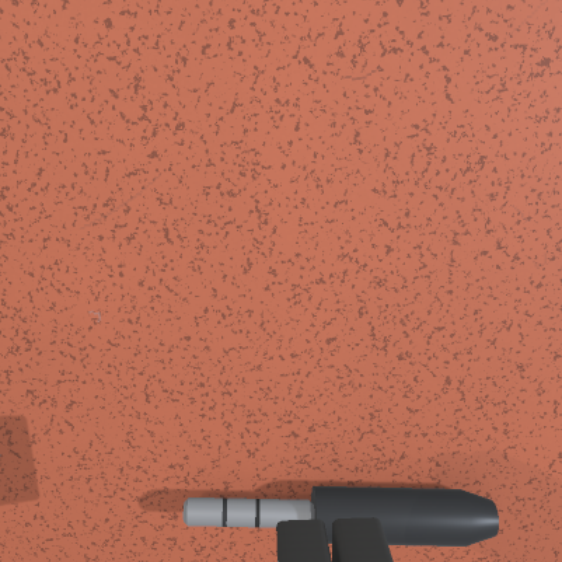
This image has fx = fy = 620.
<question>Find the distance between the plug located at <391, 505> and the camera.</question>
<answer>Roughly 0.137 metres</answer>
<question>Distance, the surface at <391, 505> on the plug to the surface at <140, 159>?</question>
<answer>Roughly 0.092 metres</answer>
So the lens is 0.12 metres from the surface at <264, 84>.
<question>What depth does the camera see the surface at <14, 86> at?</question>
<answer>Roughly 0.118 metres</answer>
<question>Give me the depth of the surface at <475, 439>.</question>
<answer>Roughly 0.144 metres</answer>
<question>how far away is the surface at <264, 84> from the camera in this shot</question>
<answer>0.12 metres</answer>
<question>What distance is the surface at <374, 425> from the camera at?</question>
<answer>Roughly 0.142 metres</answer>
